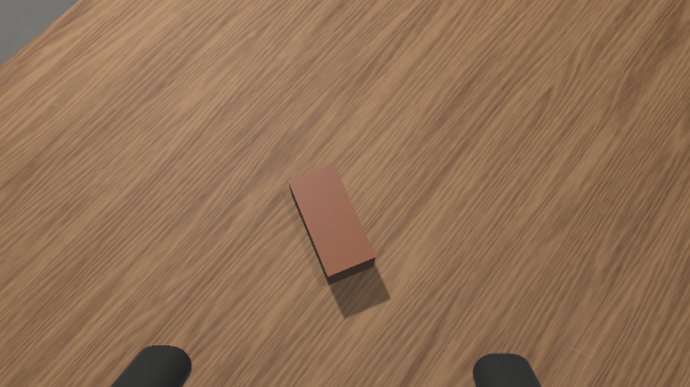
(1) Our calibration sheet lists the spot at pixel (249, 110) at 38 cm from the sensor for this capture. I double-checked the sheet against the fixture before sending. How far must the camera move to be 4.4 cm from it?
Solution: 33.6 cm
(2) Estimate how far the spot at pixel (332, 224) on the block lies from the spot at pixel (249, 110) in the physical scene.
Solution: 11.2 cm
